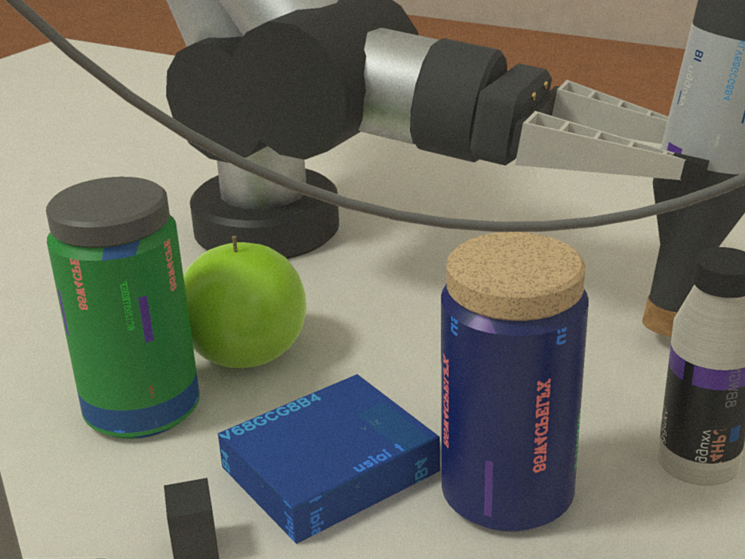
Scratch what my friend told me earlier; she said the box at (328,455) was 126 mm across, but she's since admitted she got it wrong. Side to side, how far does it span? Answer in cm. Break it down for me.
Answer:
Distance: about 56.8 cm
Endpoints: (247, 493), (407, 413)
Span in pixels = sqrt((407 - 247)^2 + (493 - 413)^2) = 179 px
Focal length: about 1050 px
Real span = distance * span in pixels / focal length = 56.8 * 179 / 1050 = 9.7 cm
